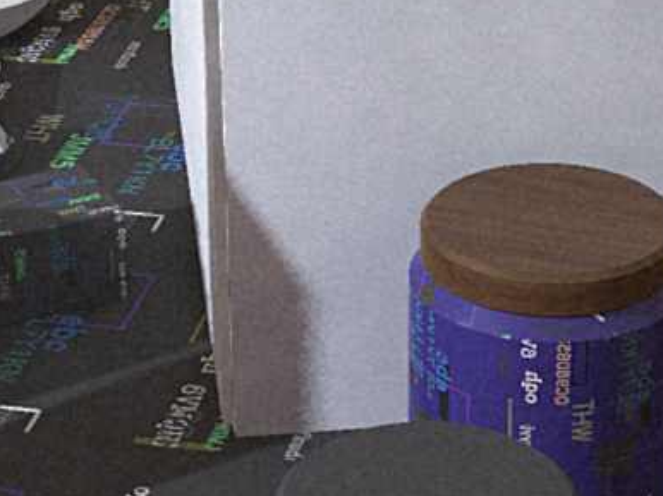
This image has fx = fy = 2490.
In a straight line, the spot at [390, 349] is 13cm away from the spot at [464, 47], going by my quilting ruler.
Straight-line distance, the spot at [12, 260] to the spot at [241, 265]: 14cm.
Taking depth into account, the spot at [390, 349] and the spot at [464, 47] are 13cm apart.
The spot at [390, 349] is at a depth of 98cm.
